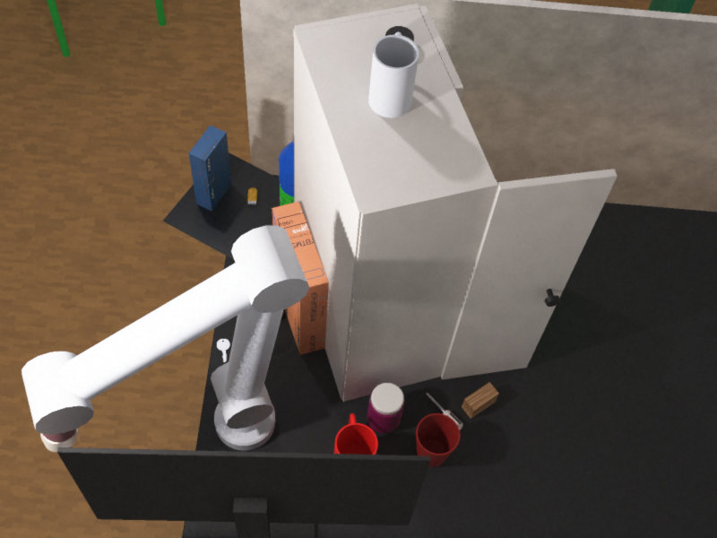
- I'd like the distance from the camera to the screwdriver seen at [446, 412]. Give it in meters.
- Around 2.01 metres.
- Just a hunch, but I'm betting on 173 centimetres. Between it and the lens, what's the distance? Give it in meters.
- Around 2.01 metres.
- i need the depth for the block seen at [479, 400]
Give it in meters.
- Around 2 metres.
